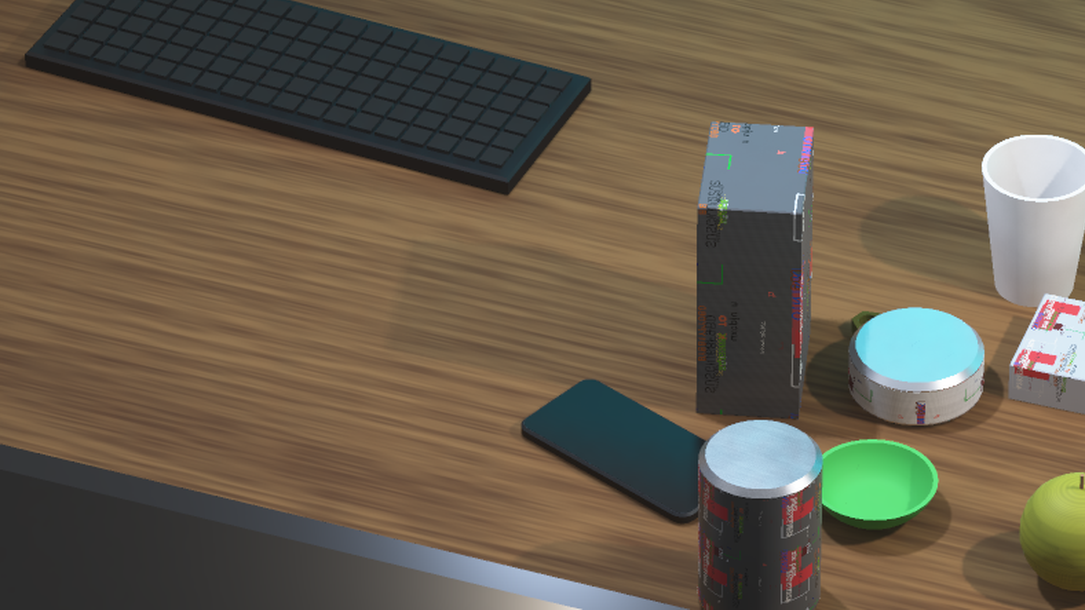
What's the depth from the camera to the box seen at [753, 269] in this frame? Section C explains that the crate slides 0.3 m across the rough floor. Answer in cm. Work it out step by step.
Physical size ≈ 18.3 cm
Edges: (751, 414), (756, 124)
Size in the image = √((756 − 751)² + (414 − 124)²) = 290 px
Focal length ≈ 6380 px
Depth = focal length × physical size ÷ size in the image = 6380 × 18.3 ÷ 290 = 402.6 cm
